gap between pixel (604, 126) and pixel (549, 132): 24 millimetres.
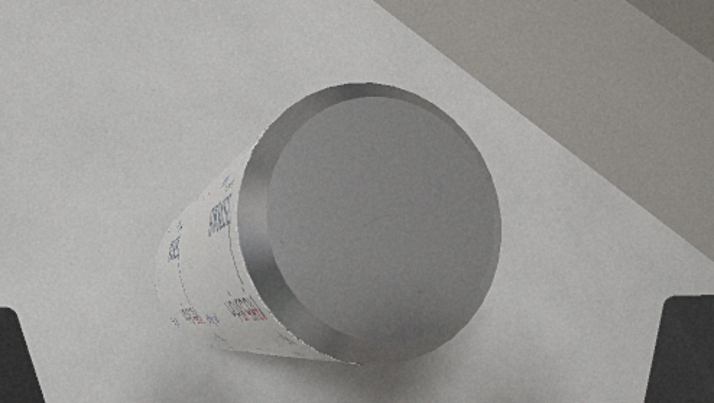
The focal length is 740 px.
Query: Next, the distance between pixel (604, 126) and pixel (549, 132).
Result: 24 millimetres
